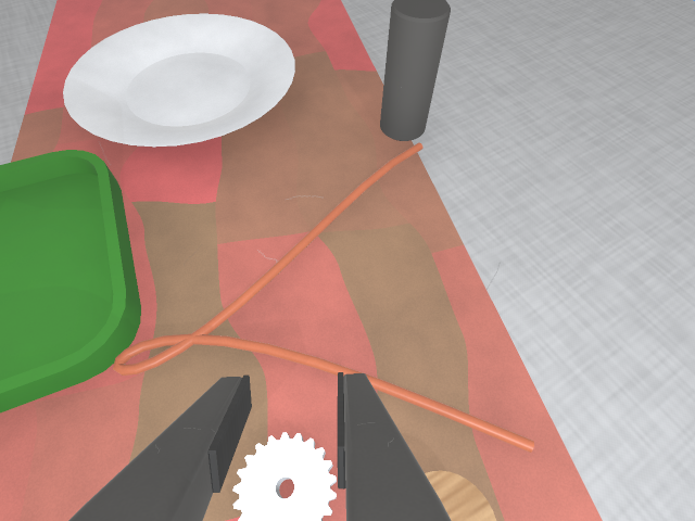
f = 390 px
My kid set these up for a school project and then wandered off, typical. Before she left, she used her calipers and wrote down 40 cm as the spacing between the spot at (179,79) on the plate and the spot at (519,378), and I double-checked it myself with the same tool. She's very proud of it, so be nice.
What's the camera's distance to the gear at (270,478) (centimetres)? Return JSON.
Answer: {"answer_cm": 19.8}
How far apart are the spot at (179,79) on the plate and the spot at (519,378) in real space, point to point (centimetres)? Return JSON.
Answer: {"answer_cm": 40}
